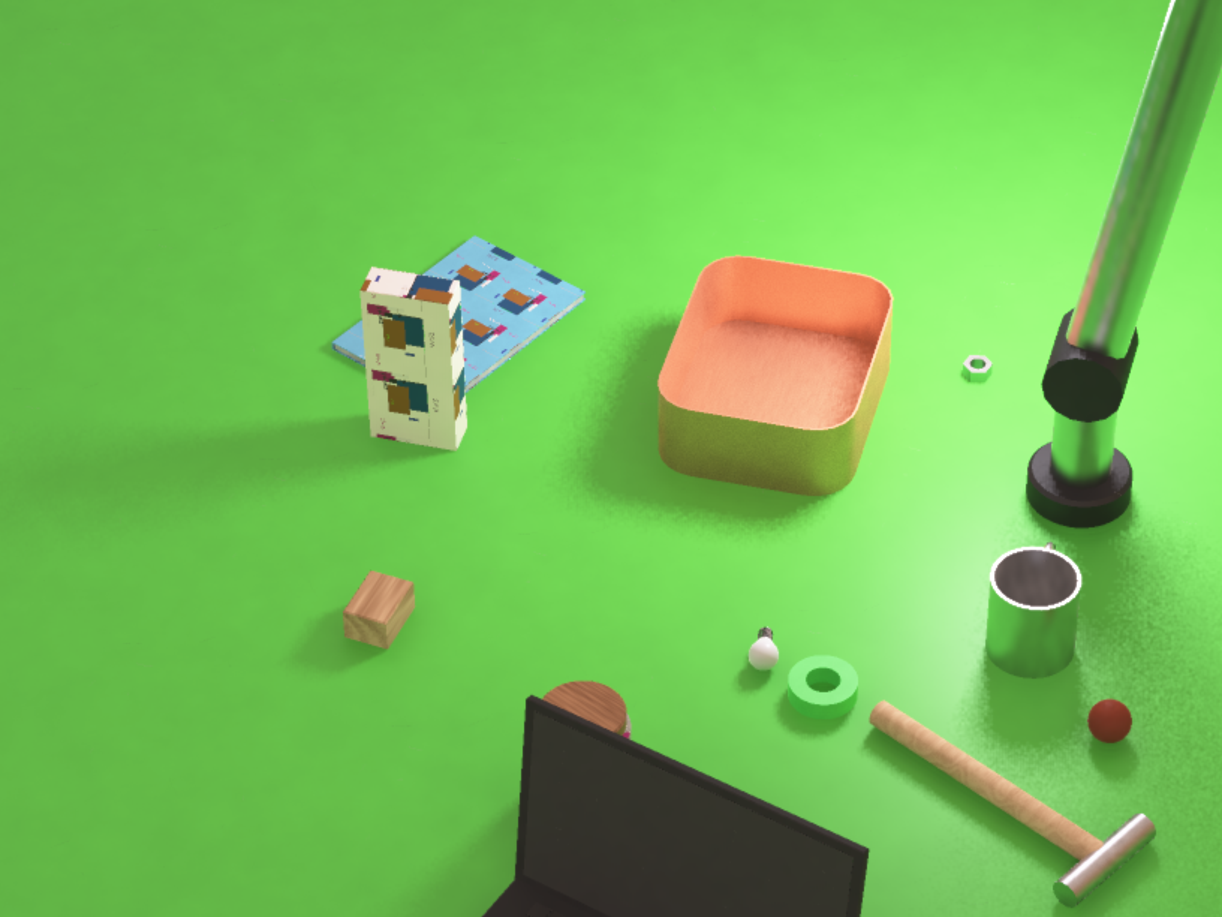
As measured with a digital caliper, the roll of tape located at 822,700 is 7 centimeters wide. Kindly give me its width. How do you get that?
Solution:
Physical size = 7.0 cm (from the question)
No estimate is needed, so the answer is 7.0 cm.
